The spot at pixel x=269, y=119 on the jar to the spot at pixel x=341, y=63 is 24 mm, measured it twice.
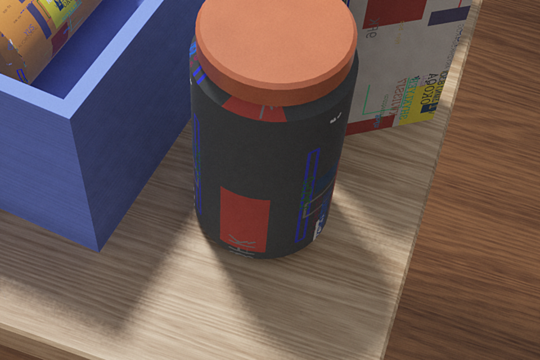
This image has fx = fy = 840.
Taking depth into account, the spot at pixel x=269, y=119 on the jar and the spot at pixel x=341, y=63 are 24 mm apart.
